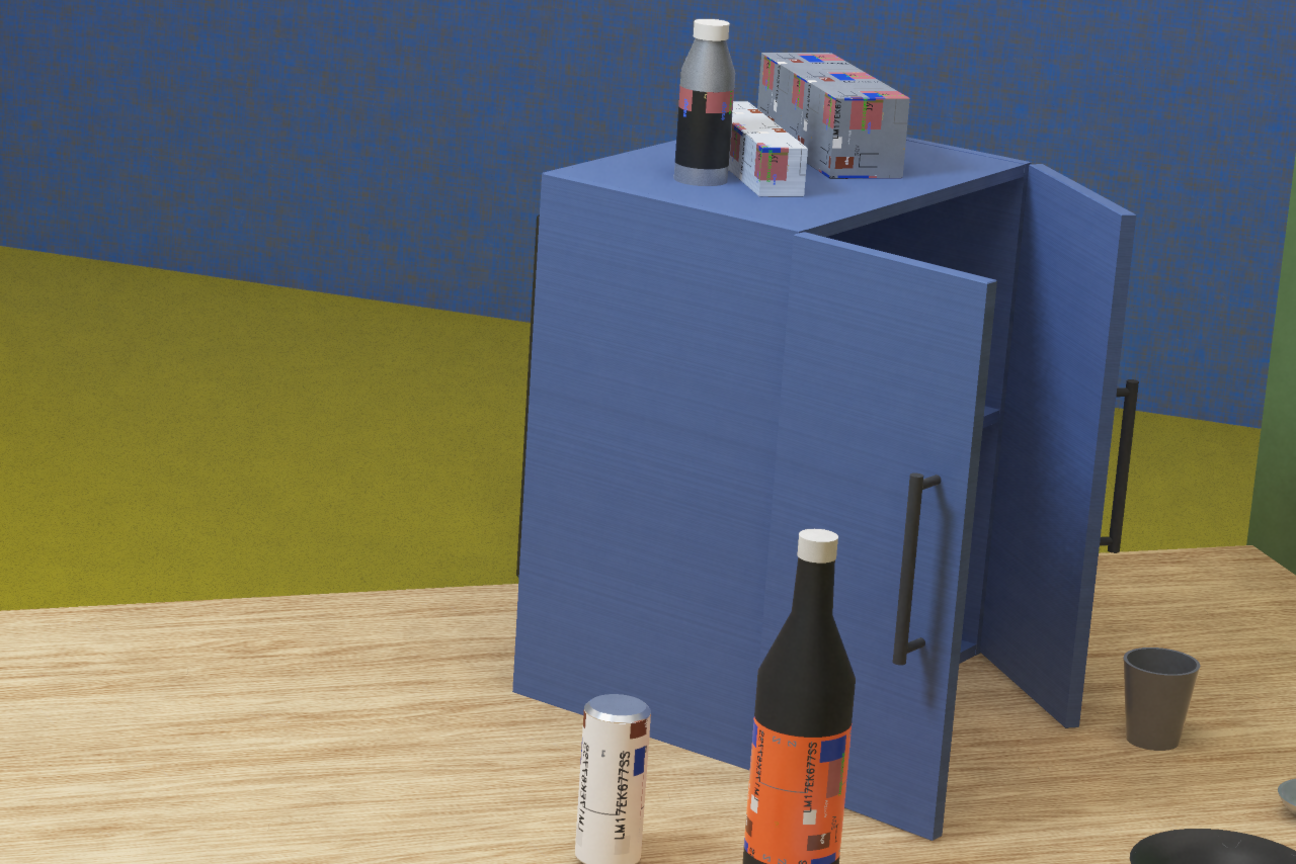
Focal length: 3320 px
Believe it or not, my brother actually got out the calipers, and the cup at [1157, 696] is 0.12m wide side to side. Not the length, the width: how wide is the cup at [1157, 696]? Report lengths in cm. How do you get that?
Physical span = 12.0 cm (as stated)
Answer: 12.0 cm
